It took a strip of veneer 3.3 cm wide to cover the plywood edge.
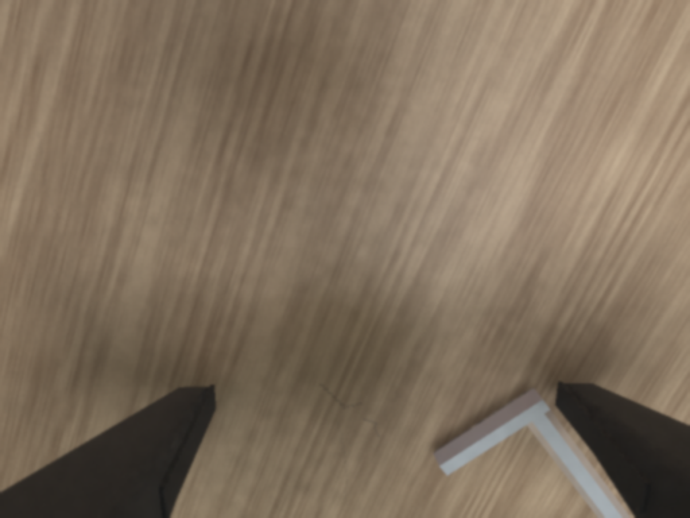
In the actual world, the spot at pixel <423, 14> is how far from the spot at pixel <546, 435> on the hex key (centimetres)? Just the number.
8.7
